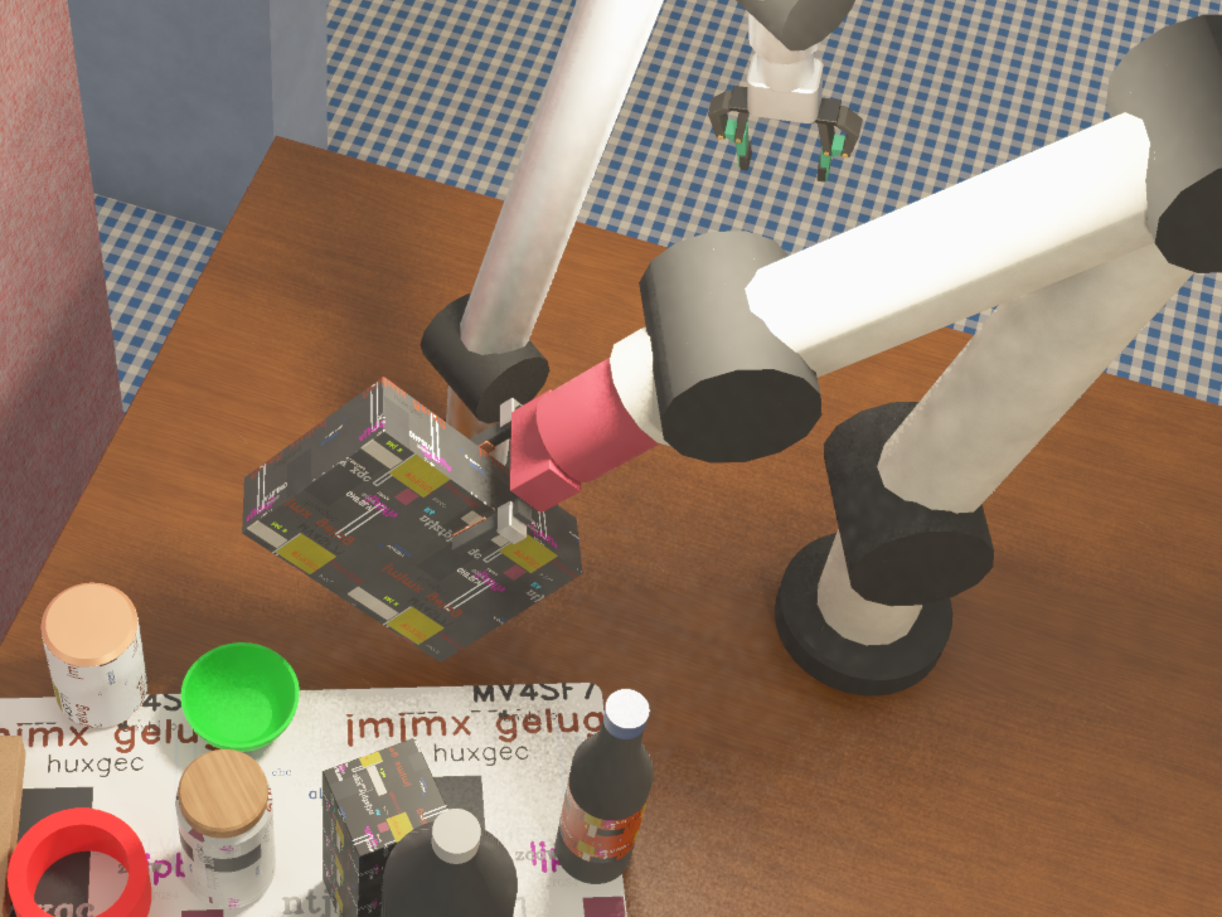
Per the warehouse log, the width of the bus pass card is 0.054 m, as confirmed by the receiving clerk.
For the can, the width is 0.07 m.
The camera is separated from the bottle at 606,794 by 1.5 m.
